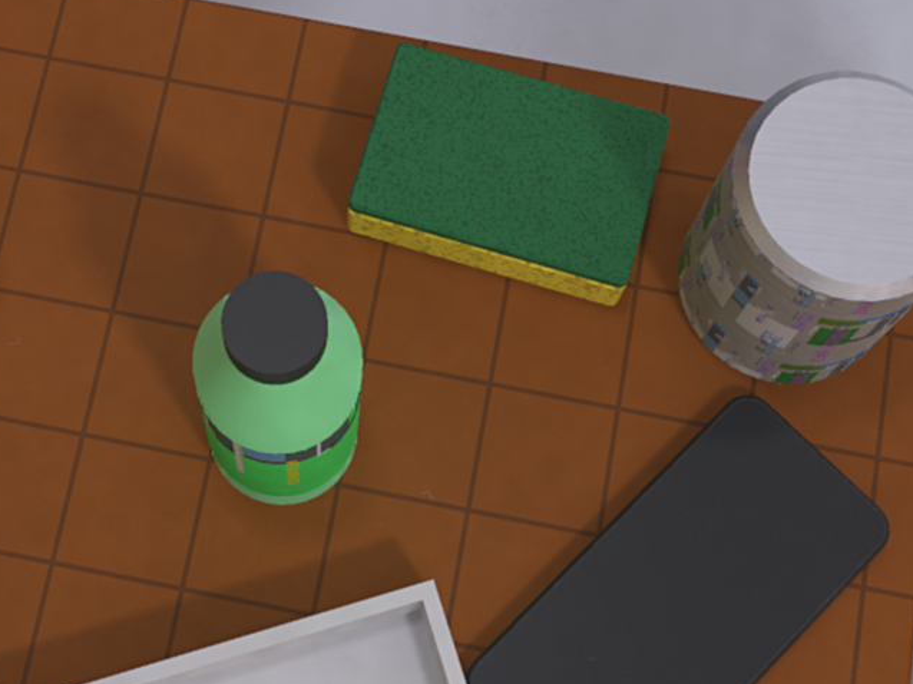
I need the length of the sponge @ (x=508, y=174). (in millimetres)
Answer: 99 mm
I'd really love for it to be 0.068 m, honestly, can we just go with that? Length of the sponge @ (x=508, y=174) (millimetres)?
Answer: 99 mm
